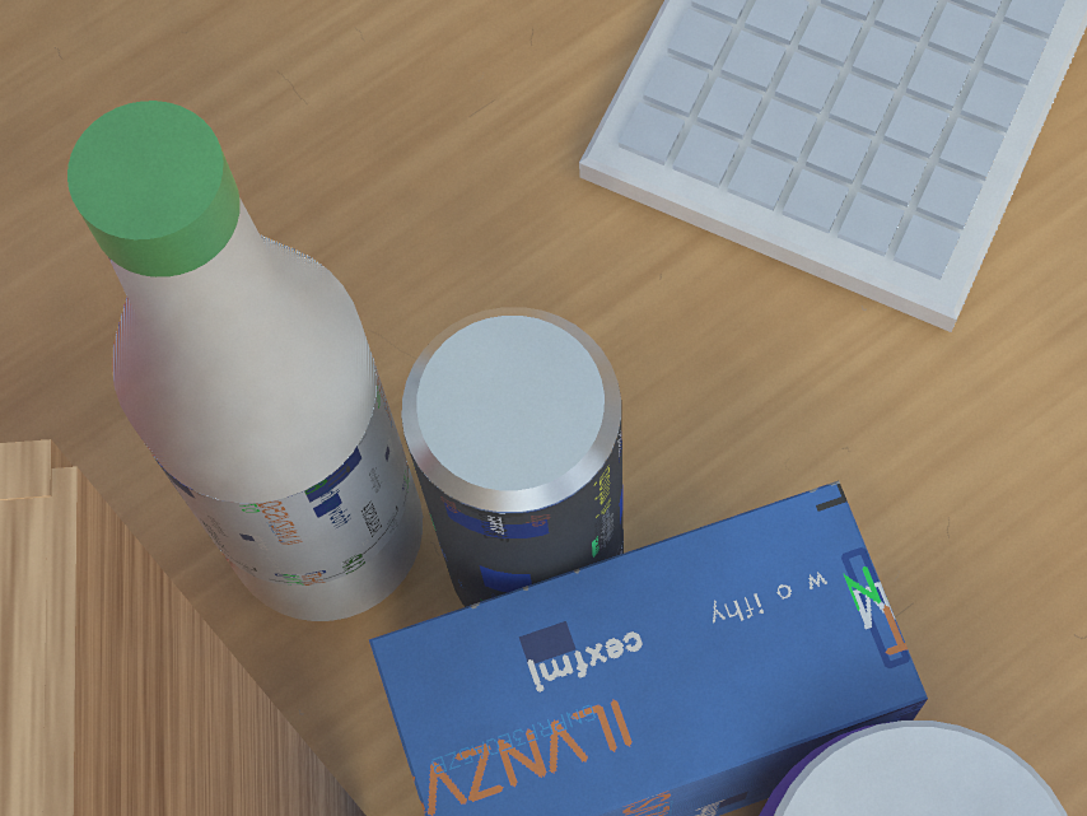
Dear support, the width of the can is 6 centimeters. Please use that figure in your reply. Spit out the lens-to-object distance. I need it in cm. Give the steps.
Physical size ~ 6.0 cm (your figure)
Edges: (417, 477), (619, 411)
Size in the image = sqrt((619 - 417)**2 + (477 - 411)**2) = 213 px
Focal length ~ 1940 px
Distance = focal length * physical size / size in the image = 1940 * 6.0 / 213 = 54.6 cm
